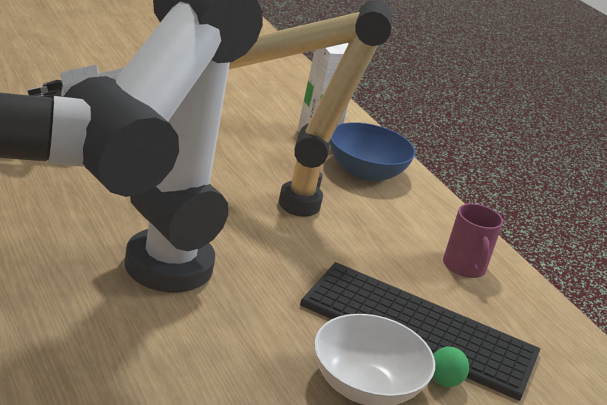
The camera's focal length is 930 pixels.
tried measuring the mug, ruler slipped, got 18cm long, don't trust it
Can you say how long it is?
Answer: approx. 13cm
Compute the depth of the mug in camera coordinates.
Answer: approx. 157cm
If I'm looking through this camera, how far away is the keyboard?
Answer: approx. 143cm
